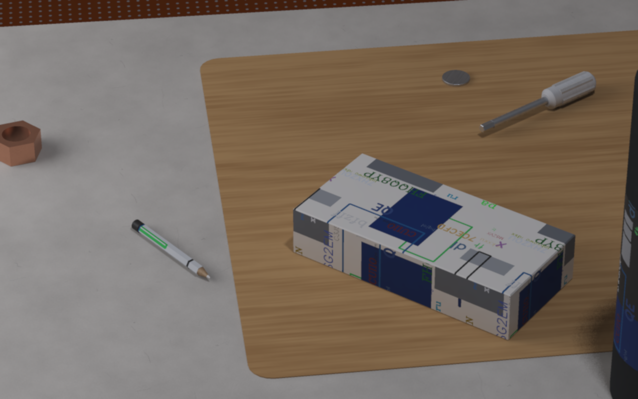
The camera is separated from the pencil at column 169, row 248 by 1.7 metres.
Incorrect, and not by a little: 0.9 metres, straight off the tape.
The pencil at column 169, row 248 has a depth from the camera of 0.9 metres.
